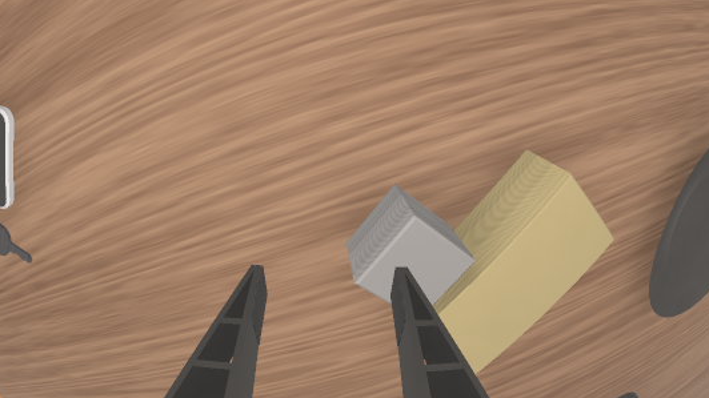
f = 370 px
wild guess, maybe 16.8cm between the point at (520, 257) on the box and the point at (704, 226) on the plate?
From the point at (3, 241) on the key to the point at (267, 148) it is 20.8cm.
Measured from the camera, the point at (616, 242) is 23.9cm away.
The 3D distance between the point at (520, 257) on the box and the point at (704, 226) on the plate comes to 26.3cm.
